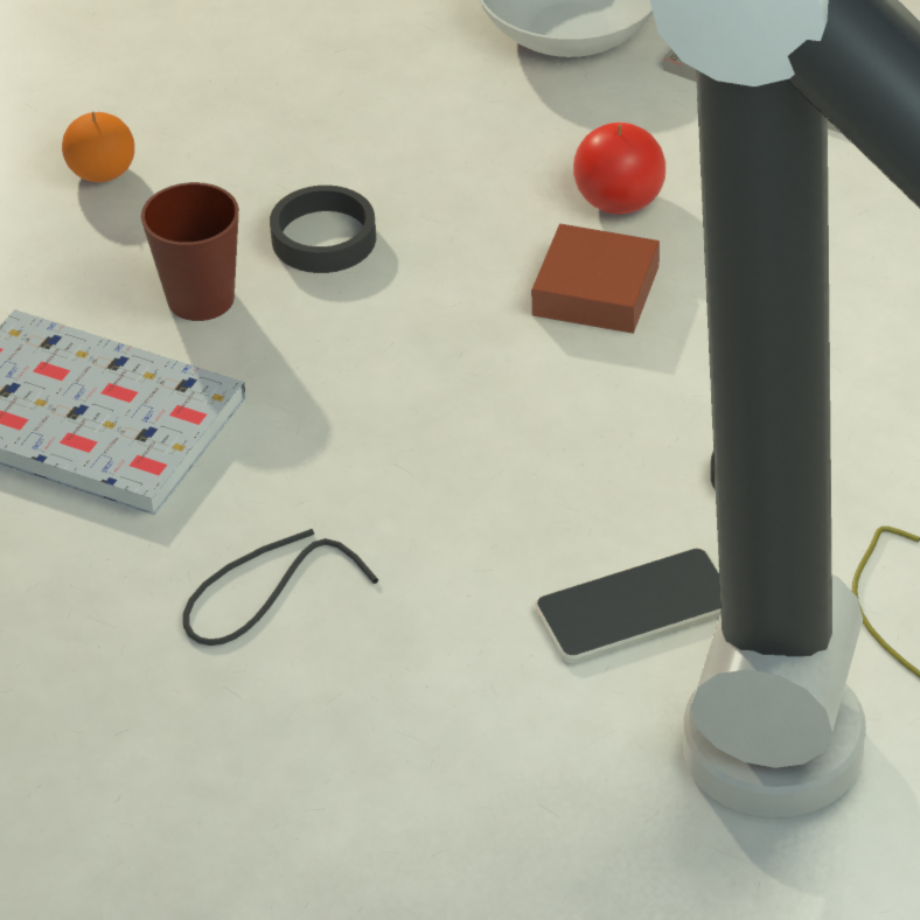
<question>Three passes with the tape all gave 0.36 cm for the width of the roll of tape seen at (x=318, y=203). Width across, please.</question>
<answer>Roughly 9 cm. The 0.36 cm figure must have the wrong number or unit.</answer>
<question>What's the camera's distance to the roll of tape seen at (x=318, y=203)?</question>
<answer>276 cm</answer>
